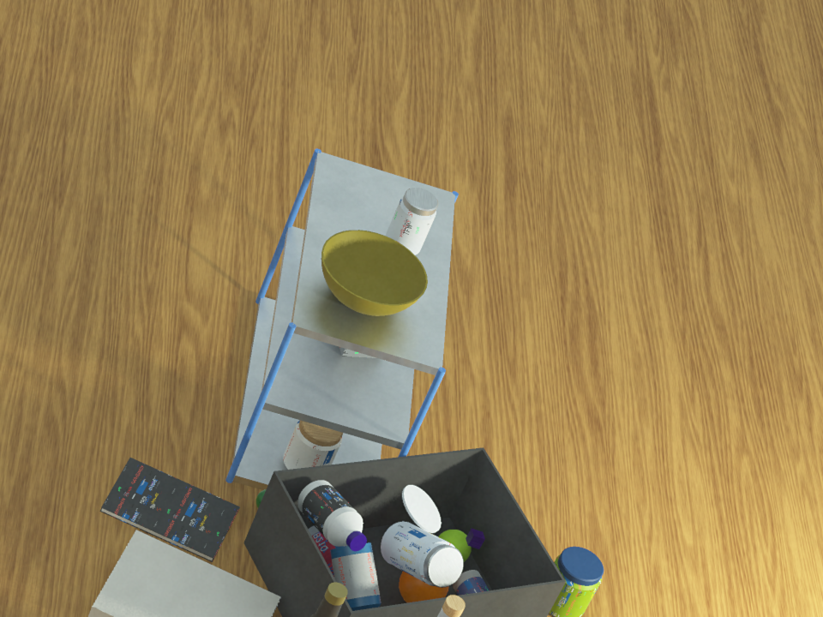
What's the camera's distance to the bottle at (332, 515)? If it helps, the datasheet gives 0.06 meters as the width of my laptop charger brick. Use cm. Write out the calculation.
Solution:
True size: about 6.2 cm
Edge pixels: (320, 531), (348, 503)
Apparent size = sqrt((348 - 320)^2 + (531 - 503)^2) = 40 px
Focal length: about 2580 px
Distance from the camera = focal length * true size / apparent size = 2580 * 6.2 / 40 = 399.9 cm
